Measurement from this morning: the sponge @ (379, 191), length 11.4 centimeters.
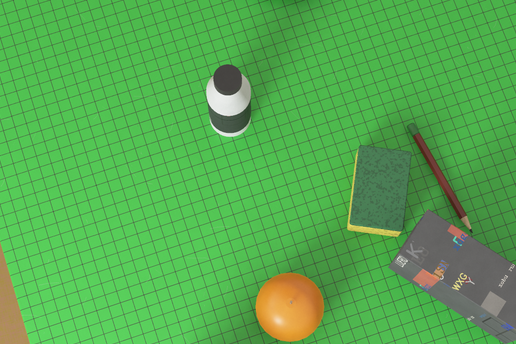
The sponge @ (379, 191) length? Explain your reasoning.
Real span = 11.4 cm (given)
So the length is 11.4 cm.
